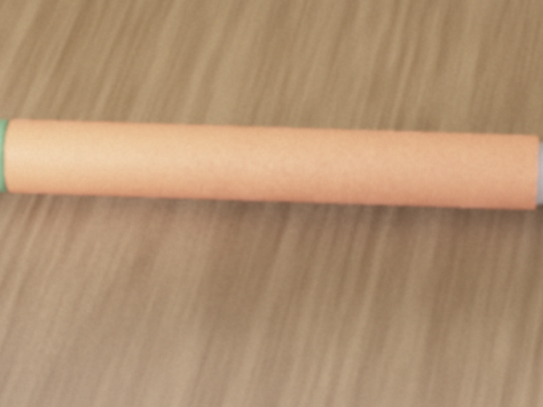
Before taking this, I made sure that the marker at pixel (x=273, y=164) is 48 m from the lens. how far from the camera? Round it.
It looks closer to 48 cm, so I'd double-check that 48 m.
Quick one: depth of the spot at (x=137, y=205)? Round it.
49 cm
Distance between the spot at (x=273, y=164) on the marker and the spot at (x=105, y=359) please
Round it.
5 cm
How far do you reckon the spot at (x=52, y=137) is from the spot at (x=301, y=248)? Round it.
5 cm
